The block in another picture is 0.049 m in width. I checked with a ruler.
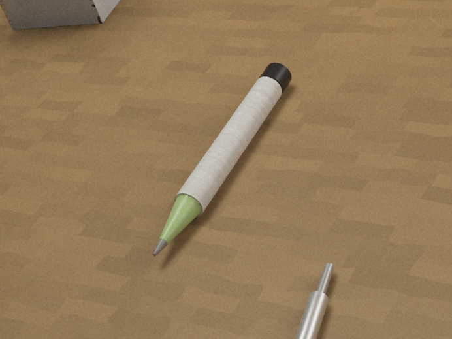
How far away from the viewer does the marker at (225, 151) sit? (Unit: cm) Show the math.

Physical span ≈ 1.4 cm
Endpoints: (206, 152), (231, 169)
Span in the image = √((231 − 206)² + (169 − 152)²) = 30 px
Focal length ≈ 1080 px
Depth = focal length × physical span ÷ span in the image = 1080 × 1.4 ÷ 30 = 50.4 cm
